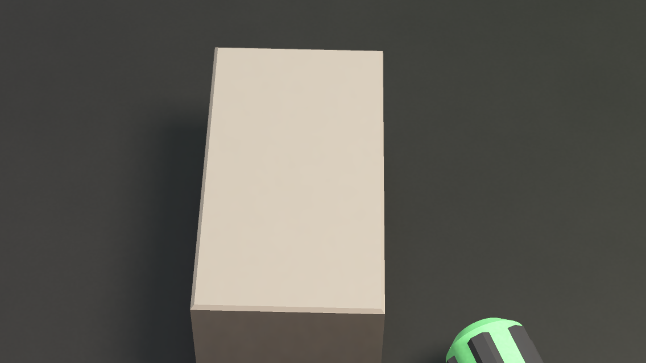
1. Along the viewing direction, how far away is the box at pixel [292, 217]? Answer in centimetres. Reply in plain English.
Around 30.5 centimeters.
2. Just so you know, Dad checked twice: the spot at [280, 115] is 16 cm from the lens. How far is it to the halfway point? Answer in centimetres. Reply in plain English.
That comes to 8 centimeters.
